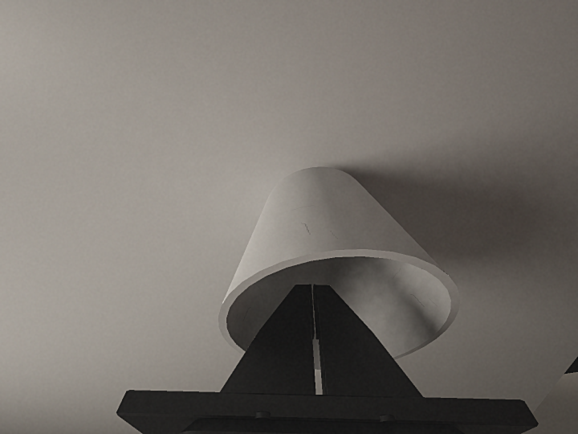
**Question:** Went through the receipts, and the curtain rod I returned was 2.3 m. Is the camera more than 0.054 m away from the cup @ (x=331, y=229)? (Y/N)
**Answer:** Y.

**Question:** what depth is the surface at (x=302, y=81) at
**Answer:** 0.108 m.

